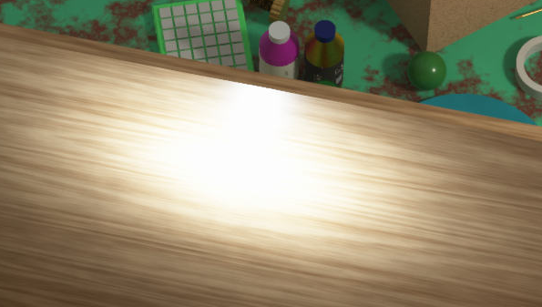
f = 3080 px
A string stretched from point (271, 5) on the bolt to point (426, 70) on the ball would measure 25 cm.
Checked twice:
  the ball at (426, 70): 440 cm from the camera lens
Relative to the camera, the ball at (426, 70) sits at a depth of 440 cm.
